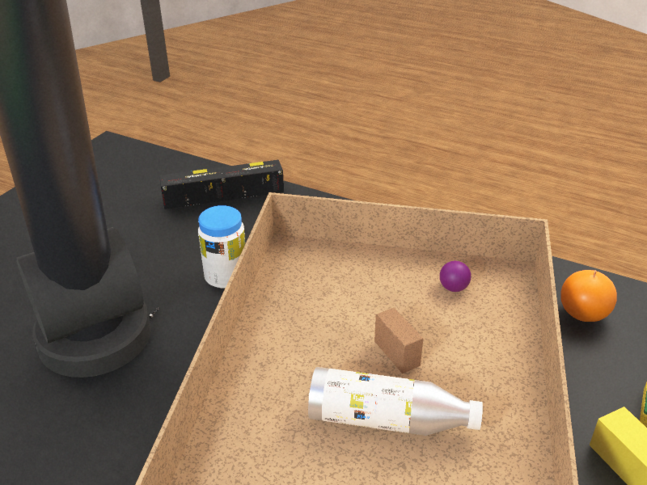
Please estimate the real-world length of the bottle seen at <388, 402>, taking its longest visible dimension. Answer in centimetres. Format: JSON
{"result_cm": 18.5}
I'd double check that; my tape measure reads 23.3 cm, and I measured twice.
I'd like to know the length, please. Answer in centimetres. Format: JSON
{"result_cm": 23.3}
